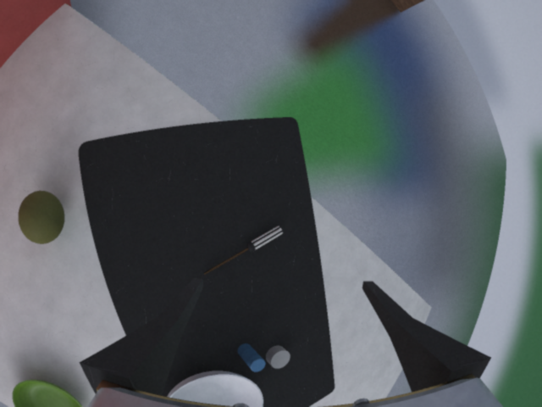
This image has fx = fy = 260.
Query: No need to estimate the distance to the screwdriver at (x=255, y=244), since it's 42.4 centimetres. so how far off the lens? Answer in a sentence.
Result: No need to estimate: it's 42.4 centimetres.
